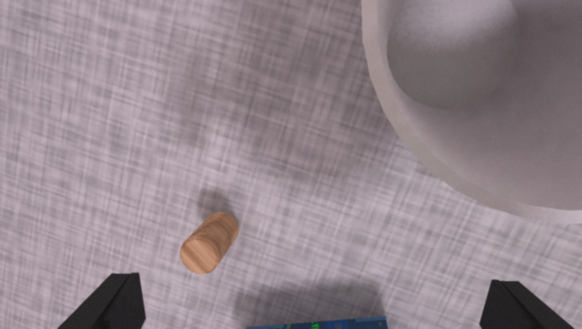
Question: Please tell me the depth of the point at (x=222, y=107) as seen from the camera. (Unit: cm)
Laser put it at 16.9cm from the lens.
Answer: You said it's 16.9cm.

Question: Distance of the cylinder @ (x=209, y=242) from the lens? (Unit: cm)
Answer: 15.1cm.

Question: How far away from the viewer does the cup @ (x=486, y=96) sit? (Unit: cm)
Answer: The depth is 14.9cm.

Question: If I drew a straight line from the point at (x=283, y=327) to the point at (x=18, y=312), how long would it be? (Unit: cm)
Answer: Straight line: 16.1cm.

